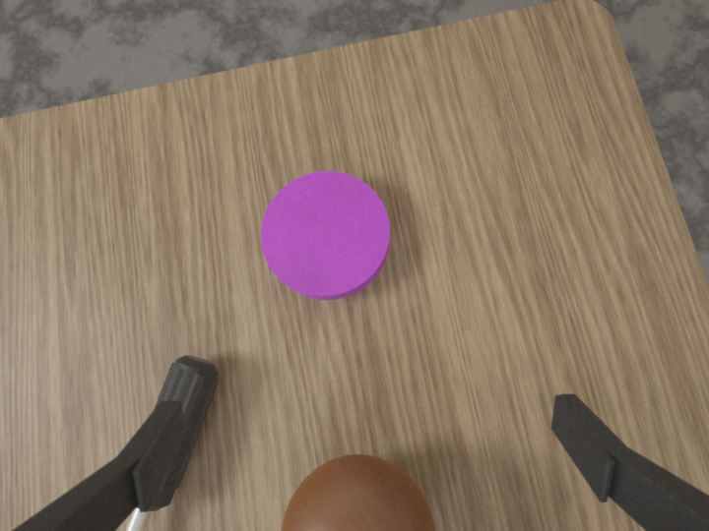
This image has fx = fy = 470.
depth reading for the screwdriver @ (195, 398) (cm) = 19.8
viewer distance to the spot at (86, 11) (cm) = 26.8
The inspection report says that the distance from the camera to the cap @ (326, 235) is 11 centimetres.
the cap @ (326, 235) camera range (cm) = 11
